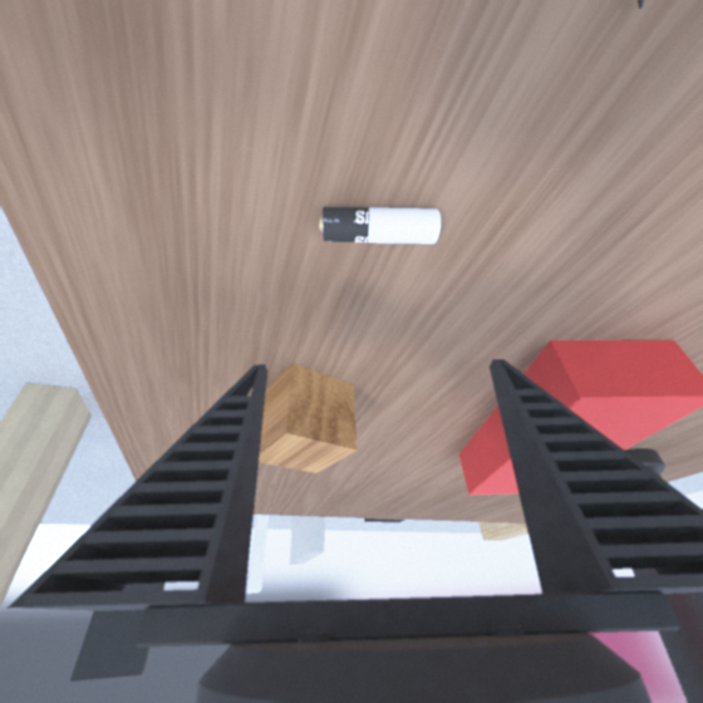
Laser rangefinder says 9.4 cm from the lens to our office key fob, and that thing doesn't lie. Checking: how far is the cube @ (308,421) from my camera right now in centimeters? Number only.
21.9
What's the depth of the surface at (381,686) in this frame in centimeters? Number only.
3.7
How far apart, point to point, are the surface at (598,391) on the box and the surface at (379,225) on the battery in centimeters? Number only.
17
